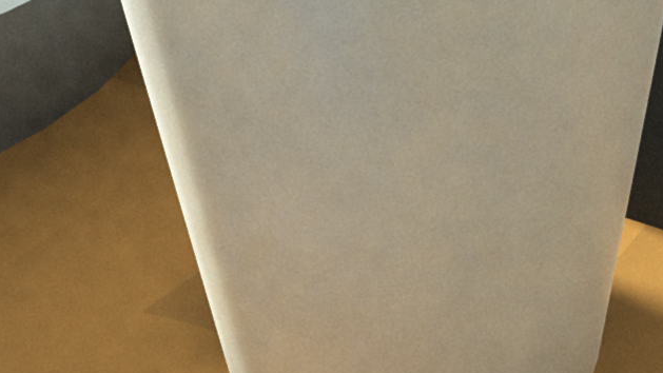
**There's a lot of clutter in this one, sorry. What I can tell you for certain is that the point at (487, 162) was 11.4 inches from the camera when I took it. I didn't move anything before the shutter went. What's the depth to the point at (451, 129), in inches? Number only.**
11.2

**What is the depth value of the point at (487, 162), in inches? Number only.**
11.4

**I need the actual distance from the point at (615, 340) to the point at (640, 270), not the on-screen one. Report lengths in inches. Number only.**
0.8

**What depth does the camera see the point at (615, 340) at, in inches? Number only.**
14

